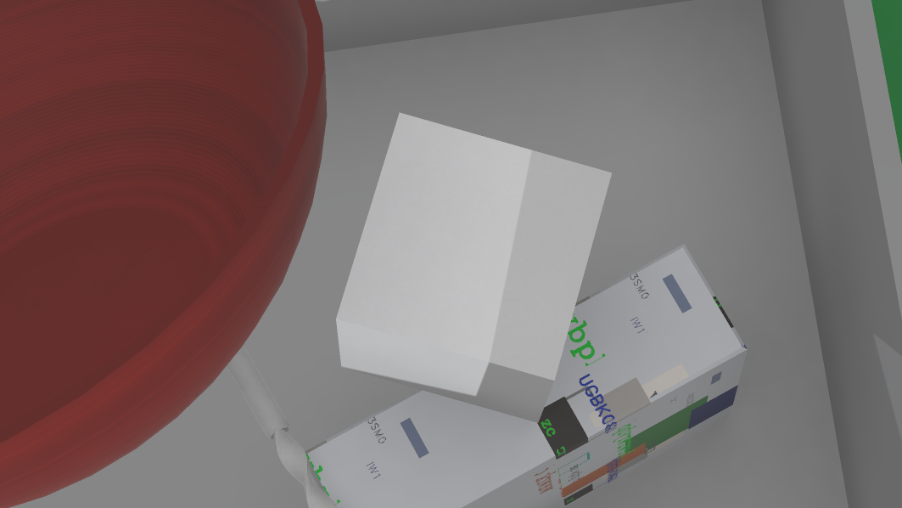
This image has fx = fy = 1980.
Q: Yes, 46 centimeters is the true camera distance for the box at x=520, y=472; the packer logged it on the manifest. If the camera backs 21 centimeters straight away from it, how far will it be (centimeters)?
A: 67 centimeters
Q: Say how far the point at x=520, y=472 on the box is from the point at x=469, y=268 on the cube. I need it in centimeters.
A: 6 centimeters
